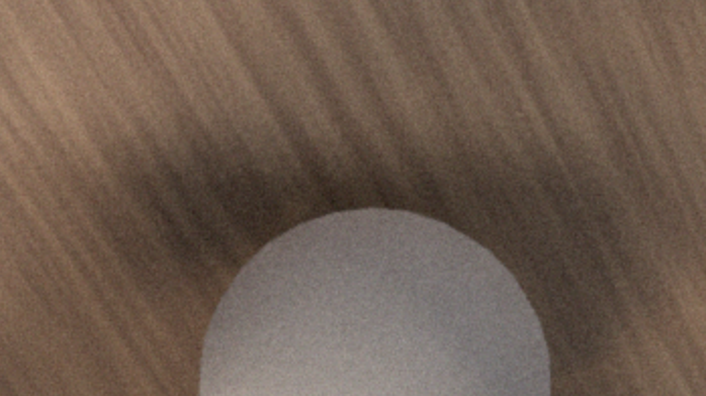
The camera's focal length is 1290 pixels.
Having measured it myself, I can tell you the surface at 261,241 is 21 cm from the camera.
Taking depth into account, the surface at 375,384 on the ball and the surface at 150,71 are 6 cm apart.
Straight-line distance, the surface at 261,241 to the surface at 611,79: 6 cm.
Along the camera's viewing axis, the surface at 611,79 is 21 cm out.
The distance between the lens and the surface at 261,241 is 21 cm.
